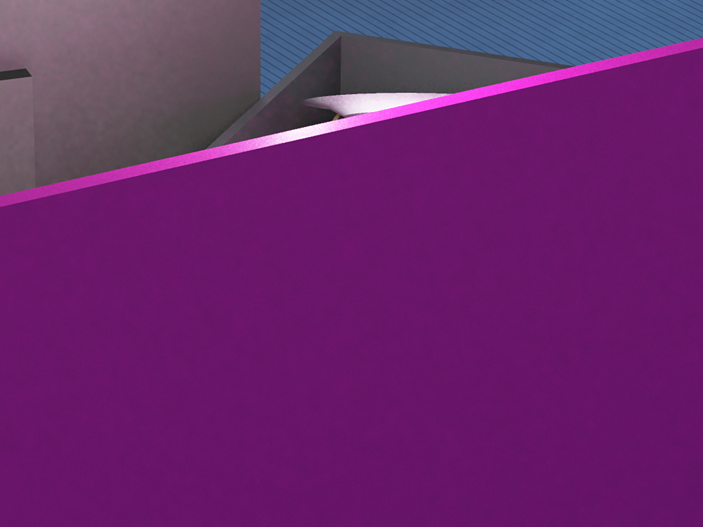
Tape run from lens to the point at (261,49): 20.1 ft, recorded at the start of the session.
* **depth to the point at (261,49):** 20.1 ft
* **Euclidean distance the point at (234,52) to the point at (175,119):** 0.3 ft
